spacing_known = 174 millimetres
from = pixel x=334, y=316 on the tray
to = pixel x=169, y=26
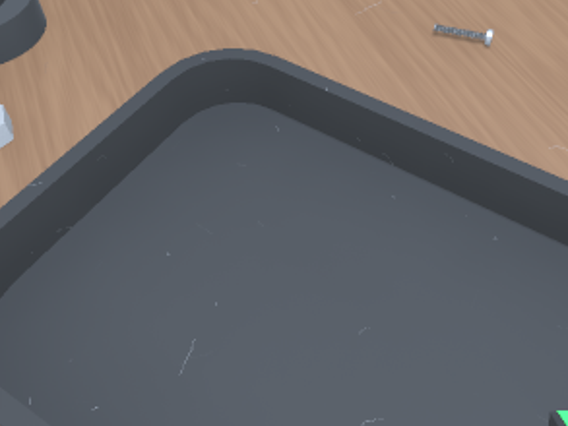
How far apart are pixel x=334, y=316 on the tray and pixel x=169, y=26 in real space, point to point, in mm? 174
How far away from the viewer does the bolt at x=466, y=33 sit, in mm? 286
